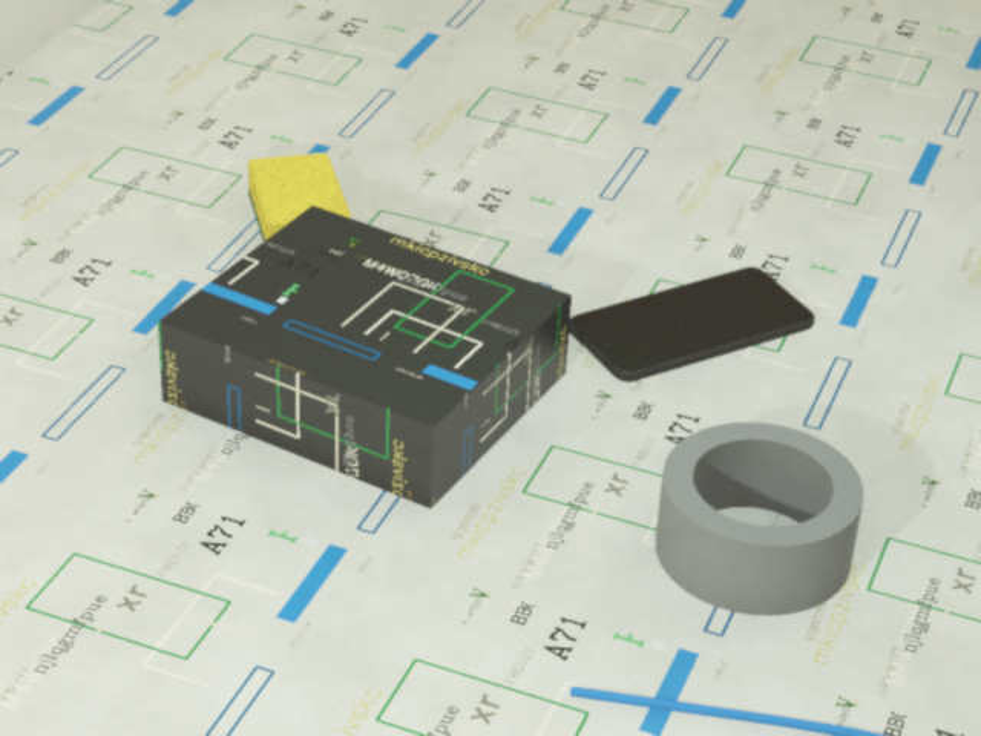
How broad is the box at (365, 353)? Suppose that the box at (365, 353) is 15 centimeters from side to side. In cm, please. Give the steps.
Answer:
True span = 15.0 cm (as stated)
No estimate is needed, so the answer is 15.0 cm.
